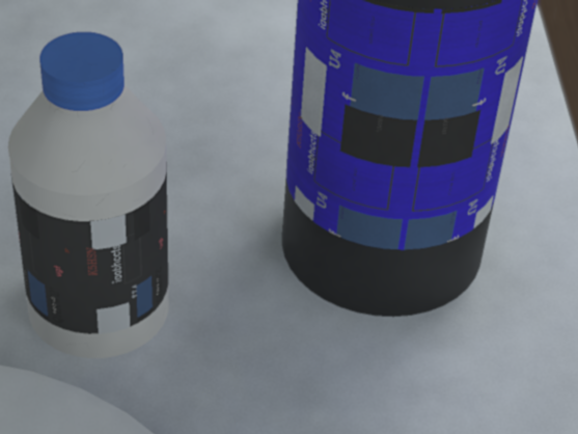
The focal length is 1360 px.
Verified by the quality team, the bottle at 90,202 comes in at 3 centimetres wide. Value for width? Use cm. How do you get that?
Real size ≈ 3.0 cm (given)
Answer: 3.0 cm
